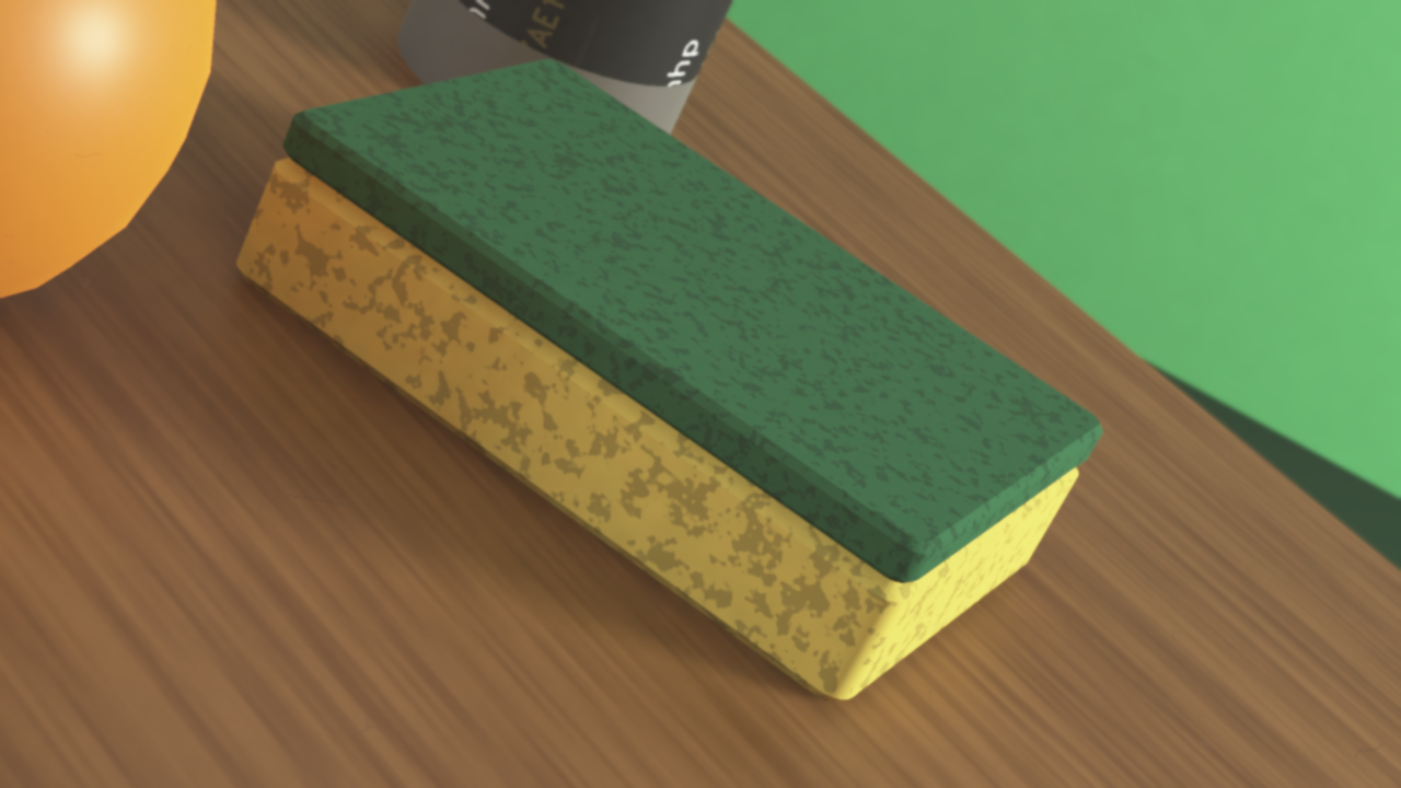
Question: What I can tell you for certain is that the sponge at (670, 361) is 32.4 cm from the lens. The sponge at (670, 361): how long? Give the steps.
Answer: Distance ≈ 32.4 cm (from the question)
Edges: (293, 118), (998, 583)
Size in pixels = √((998 − 293)² + (583 − 118)²) = 845 px
Focal length ≈ 2570 px
Actual size = distance × size in pixels ÷ focal length = 32.4 × 845 ÷ 2570 = 10.7 cm
